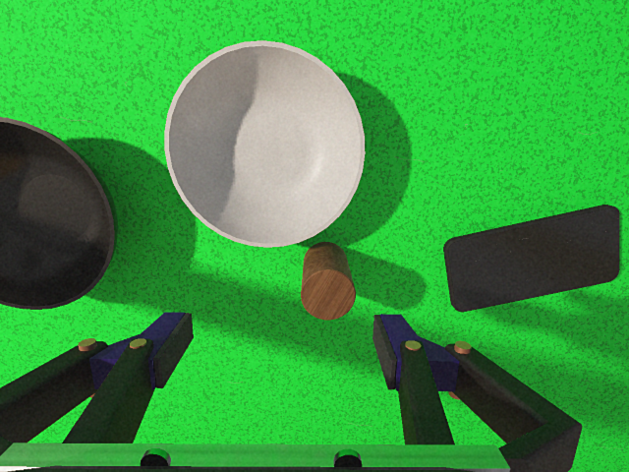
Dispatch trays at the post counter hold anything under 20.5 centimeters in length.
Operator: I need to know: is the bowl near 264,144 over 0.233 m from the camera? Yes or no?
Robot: Yes.
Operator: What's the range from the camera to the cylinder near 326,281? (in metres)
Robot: 0.24
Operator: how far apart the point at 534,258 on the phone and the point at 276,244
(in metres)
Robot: 0.218
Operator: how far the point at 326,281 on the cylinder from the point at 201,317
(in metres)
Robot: 0.145
